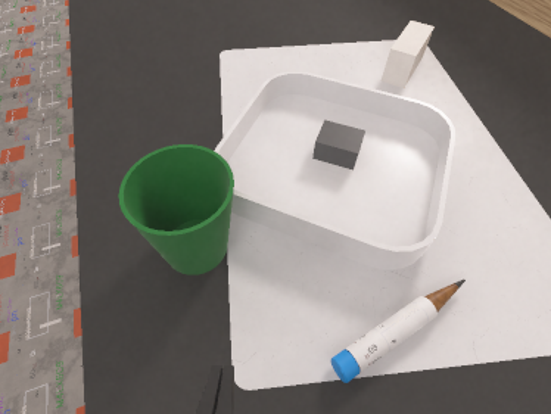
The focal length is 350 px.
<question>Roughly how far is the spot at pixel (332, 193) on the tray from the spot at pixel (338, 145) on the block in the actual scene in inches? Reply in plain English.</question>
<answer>They're about 1.9 in apart.</answer>
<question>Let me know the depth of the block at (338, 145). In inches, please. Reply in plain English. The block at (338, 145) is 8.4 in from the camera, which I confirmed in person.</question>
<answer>8.4 in, as you mentioned.</answer>
